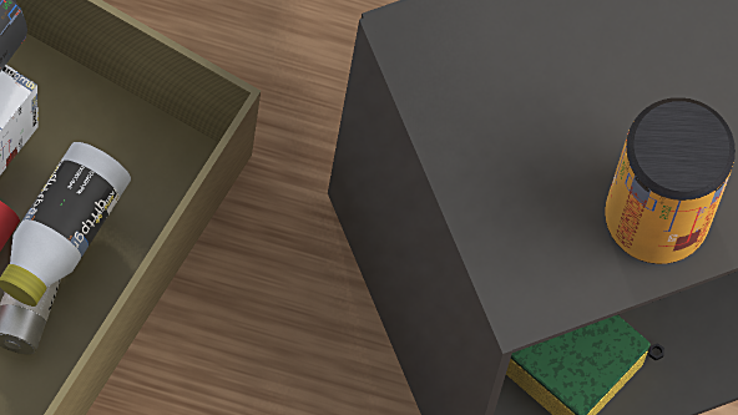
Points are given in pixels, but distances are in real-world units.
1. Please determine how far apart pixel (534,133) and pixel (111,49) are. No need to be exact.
0.4 m
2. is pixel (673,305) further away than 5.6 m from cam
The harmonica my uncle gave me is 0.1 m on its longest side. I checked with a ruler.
nope
